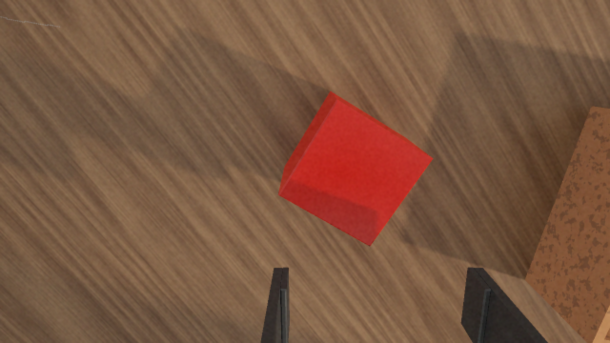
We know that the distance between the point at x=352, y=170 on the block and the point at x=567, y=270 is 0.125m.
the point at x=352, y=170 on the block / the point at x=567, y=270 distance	0.125m
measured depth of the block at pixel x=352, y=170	0.15m
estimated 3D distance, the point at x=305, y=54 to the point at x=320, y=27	0.014m
